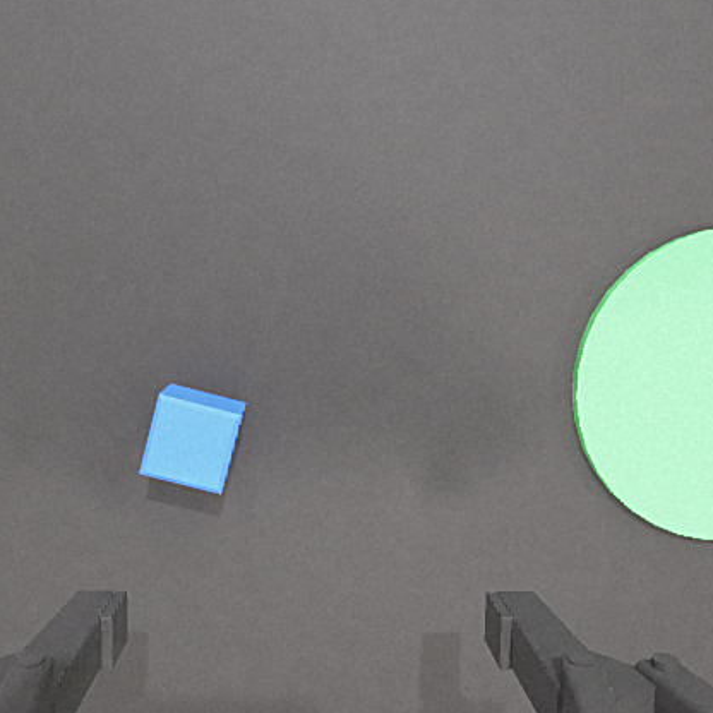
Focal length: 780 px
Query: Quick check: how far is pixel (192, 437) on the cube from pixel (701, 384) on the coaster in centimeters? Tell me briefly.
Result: approx 14.8 cm
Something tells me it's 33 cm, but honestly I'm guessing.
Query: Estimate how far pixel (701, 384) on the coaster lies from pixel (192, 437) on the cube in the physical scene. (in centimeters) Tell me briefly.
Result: About 14.8 cm apart.
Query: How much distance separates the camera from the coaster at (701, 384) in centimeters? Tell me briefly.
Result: Approximately 23.2 cm.
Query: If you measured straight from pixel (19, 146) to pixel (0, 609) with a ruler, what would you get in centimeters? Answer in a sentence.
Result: I'd say 13.5 cm.
